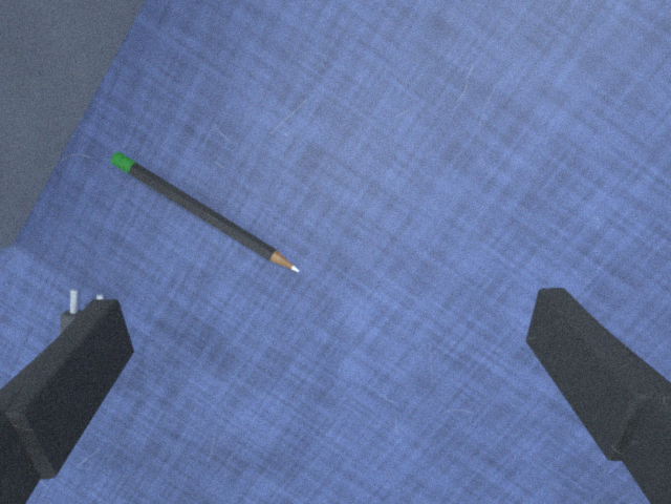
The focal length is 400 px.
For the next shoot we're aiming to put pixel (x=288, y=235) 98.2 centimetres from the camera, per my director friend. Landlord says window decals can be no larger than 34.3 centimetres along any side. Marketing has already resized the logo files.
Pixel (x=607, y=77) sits 21.7 centimetres from the camera.
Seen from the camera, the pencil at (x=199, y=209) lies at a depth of 25.1 centimetres.
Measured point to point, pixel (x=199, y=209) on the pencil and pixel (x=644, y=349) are 28.9 centimetres apart.
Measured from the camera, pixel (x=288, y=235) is 25.7 centimetres away.
